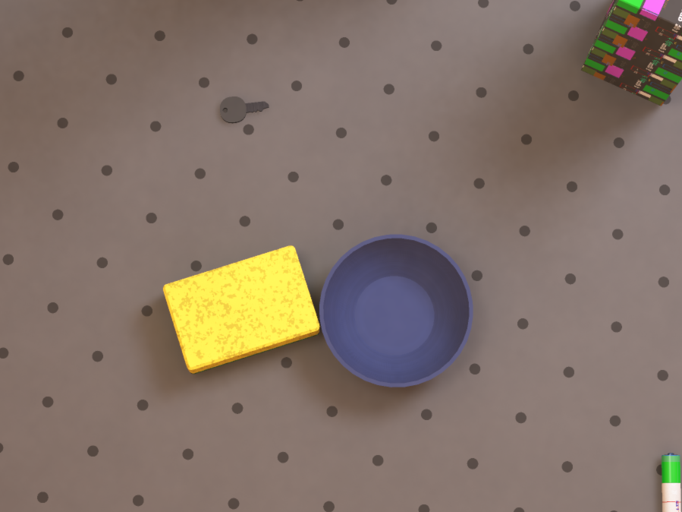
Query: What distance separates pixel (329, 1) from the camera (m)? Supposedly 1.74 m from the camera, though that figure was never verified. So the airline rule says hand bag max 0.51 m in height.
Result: Approximately 1.69 m
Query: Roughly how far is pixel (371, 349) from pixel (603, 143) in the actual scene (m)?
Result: Approximately 0.25 m
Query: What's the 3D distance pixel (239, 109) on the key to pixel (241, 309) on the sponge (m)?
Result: Approximately 0.17 m
